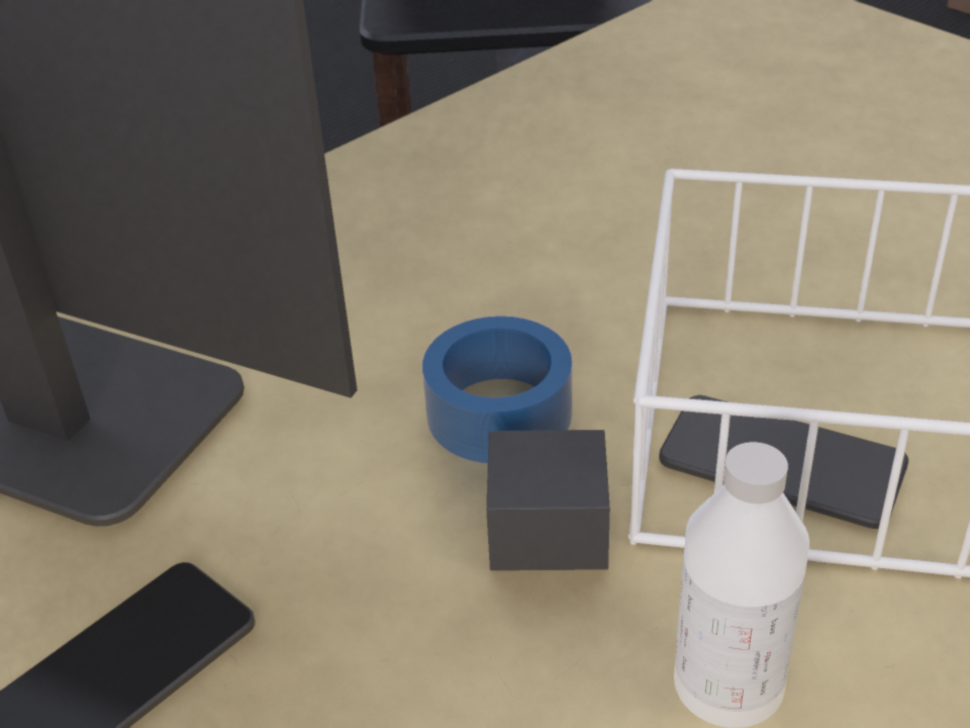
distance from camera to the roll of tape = 95 centimeters.
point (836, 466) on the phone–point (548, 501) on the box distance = 21 centimeters.
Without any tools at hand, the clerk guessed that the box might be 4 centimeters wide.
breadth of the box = 7 centimeters.
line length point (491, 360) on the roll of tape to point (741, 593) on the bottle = 34 centimeters.
